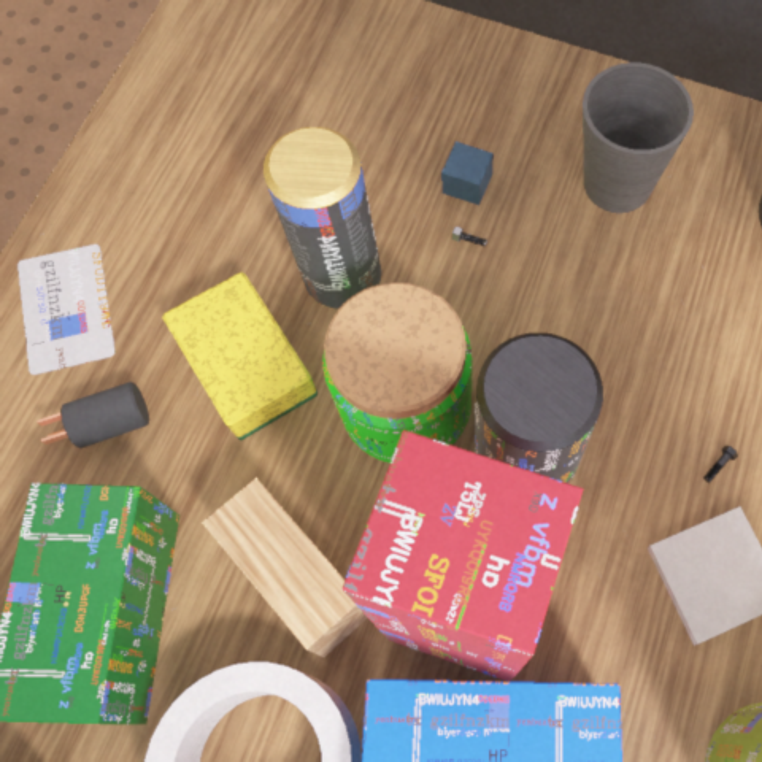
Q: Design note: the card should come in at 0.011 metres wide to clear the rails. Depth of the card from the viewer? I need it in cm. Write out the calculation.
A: Actual span ≈ 5.3 cm
Edge pixels: (24, 315), (106, 303)
Span in pixels = √((106 - 24)² + (315 - 303)²) = 83 px
Focal length ≈ 900 px
Distance = focal length × actual span / span in pixels = 900 × 5.3 / 83 = 57.5 cm
